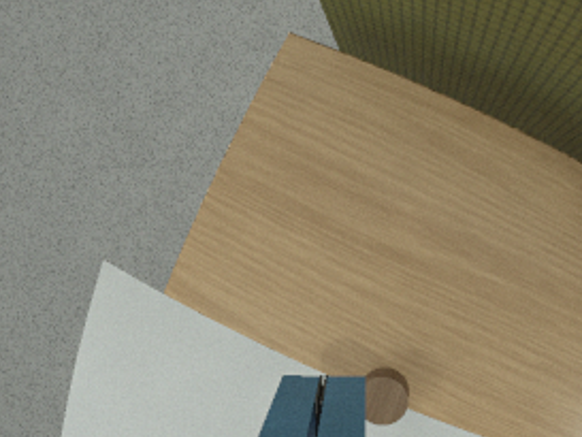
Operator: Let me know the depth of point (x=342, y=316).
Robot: It's roughly 35.5 cm from the lens.
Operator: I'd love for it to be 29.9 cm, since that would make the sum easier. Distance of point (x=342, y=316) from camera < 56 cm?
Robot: yes
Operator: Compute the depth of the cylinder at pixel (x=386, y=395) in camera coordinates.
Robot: About 31.4 cm from the camera.
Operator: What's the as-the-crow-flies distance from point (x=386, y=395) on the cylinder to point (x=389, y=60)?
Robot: Straight line: 36.1 cm.
